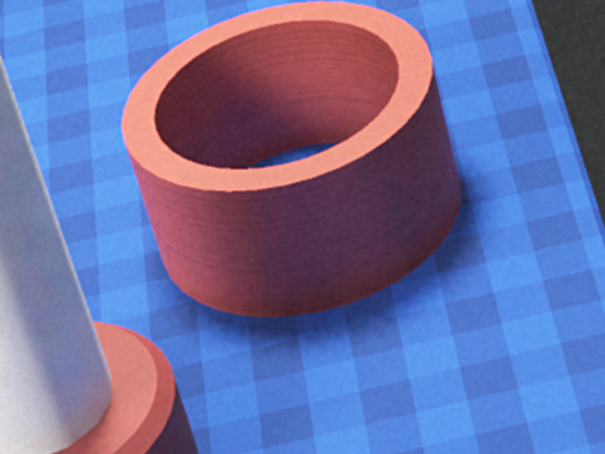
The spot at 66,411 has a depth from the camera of 27.9 in.
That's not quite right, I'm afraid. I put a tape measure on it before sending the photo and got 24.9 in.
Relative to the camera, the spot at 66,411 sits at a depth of 24.9 in.
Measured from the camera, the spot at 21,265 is 23.9 in away.
